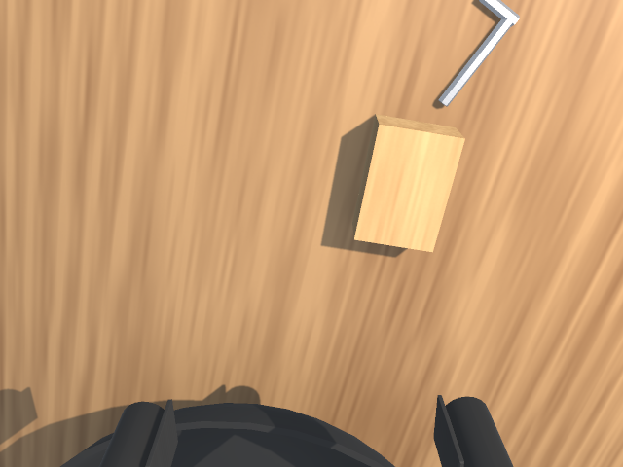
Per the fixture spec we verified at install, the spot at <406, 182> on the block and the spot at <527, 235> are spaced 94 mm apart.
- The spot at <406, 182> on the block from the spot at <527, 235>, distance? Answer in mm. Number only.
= 94
